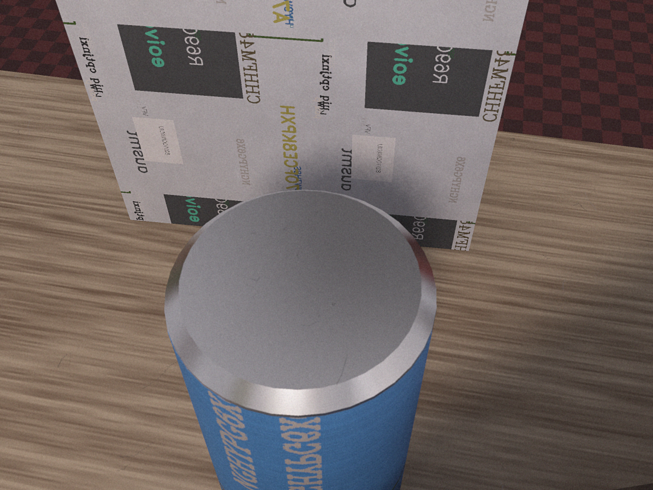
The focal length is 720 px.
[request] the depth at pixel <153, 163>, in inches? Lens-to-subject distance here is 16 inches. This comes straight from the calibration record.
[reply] The distance between the lens and pixel <153, 163> is 16 inches.
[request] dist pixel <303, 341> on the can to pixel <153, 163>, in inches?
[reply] From pixel <303, 341> on the can to pixel <153, 163> it is 9 inches.
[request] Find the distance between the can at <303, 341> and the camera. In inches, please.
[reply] The camera depth at the can at <303, 341> is 8.3 inches.
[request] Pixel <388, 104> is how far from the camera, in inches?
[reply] The camera is separated from pixel <388, 104> by 13.9 inches.
